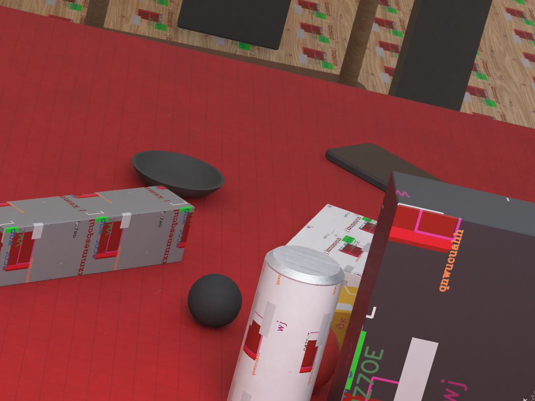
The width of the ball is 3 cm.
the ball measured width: 3 cm
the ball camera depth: 126 cm
